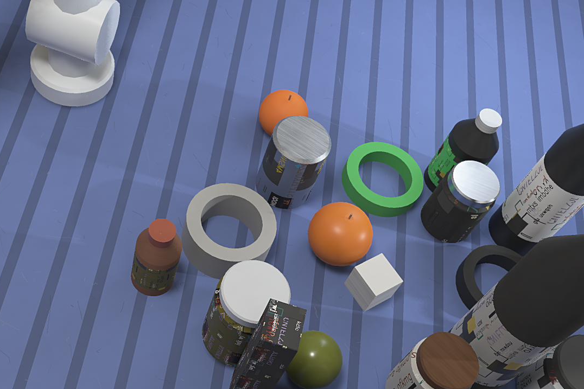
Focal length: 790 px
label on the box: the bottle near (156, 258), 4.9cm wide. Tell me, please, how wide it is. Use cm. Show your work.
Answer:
Real size = 4.9 cm (your figure)
So the width is 4.9 cm.
